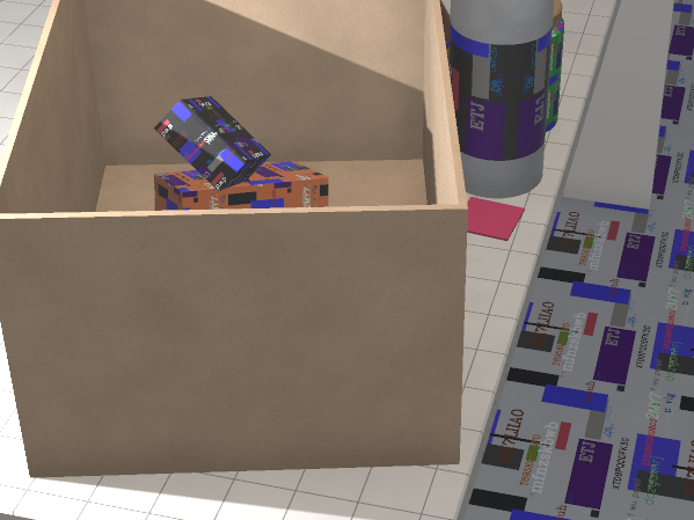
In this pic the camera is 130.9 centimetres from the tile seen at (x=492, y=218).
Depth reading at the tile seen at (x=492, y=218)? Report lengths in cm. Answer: 130.9
